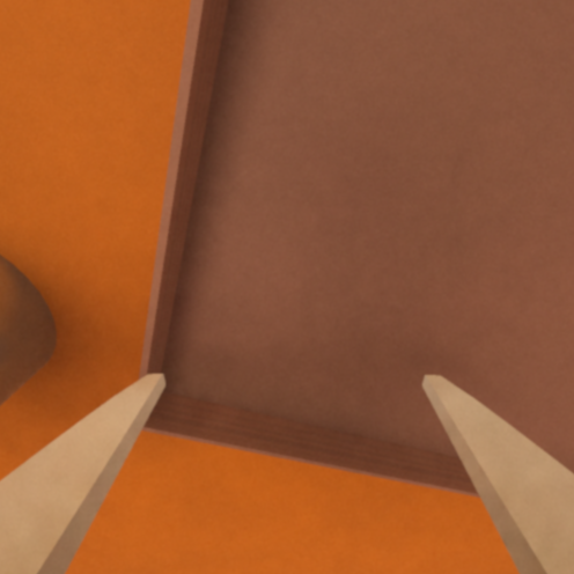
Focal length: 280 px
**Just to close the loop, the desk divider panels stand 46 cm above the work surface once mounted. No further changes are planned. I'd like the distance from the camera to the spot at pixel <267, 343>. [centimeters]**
10.8 cm

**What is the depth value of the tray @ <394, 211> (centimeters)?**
8.3 cm

